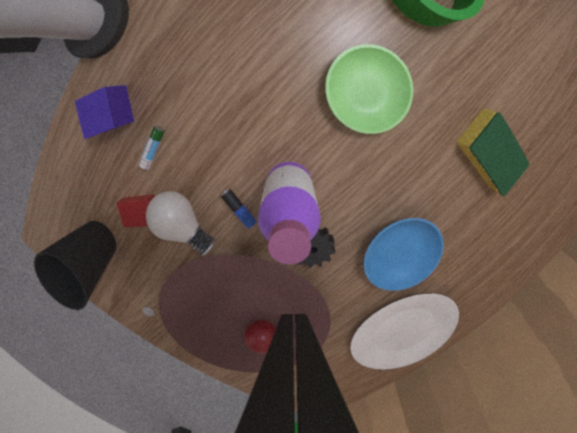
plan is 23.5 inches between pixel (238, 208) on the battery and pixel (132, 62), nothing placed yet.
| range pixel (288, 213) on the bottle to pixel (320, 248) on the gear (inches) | 5.3 |
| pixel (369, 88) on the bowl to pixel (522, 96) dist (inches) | 8.8 |
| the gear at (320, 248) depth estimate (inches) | 13 |
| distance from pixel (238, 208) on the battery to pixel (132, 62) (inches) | 8.2 |
